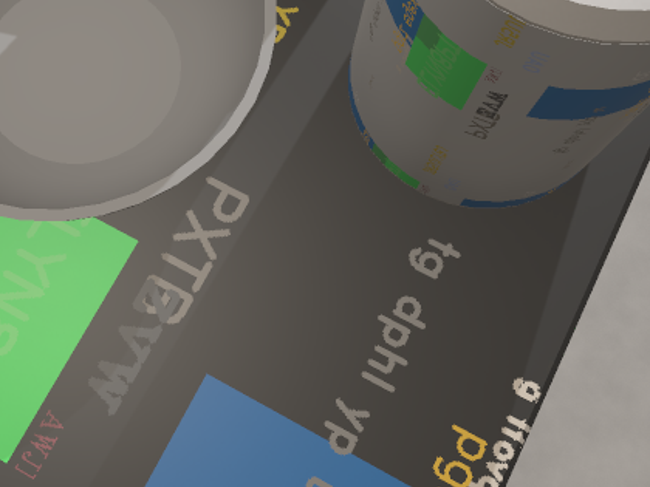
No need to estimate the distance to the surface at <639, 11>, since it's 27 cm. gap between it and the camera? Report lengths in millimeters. 270 mm
